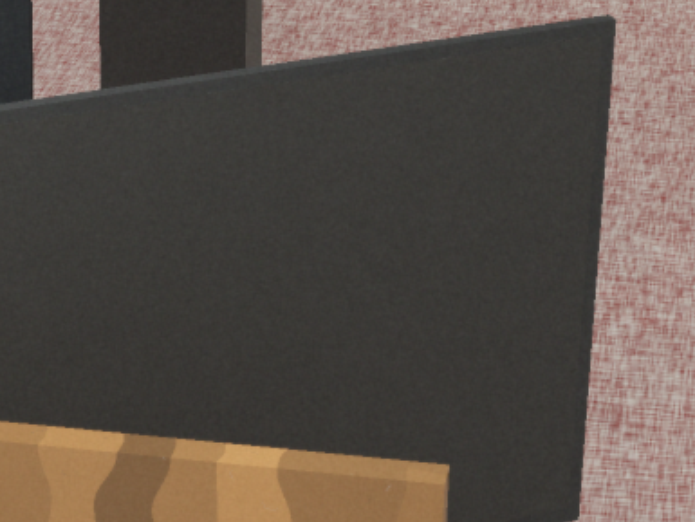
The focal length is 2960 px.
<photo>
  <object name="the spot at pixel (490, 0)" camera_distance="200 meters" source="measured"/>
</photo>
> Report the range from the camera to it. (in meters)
Roughly 5.11 meters. The 200 meters figure must have the wrong number or unit.
